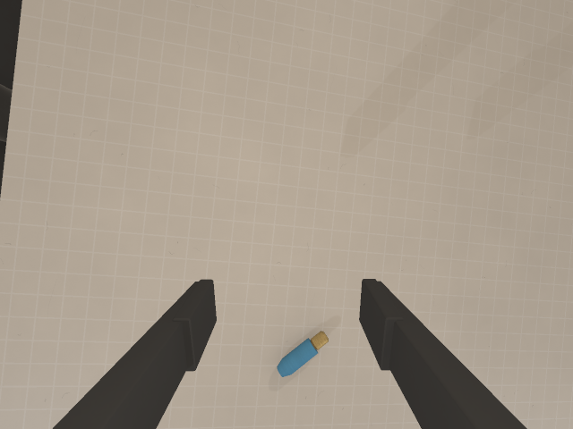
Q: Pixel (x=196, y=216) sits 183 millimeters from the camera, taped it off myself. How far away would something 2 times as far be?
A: 366 millimeters
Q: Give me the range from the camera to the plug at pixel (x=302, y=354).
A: approximately 183 millimeters
